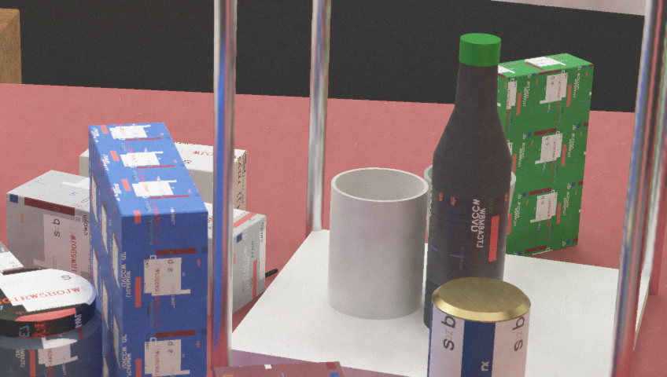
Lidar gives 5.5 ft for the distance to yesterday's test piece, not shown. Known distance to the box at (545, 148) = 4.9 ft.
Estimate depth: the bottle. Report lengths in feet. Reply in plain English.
Depth: 4.2 ft.

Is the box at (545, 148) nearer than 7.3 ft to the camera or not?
Yes.

